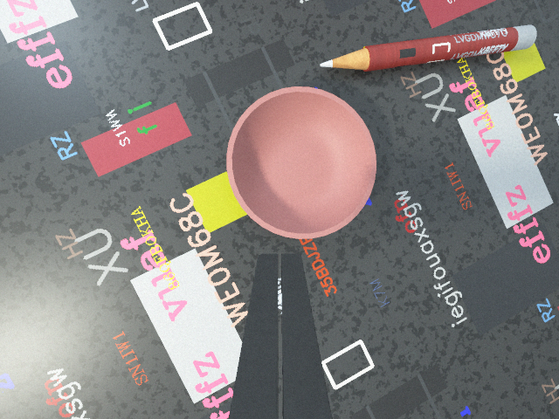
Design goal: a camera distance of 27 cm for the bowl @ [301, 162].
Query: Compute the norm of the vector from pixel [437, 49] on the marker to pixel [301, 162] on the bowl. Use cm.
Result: 11.1
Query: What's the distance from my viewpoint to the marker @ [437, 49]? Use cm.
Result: 20.9
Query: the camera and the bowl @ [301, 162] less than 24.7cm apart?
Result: Yes
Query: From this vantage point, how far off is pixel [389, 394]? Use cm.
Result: 21.6
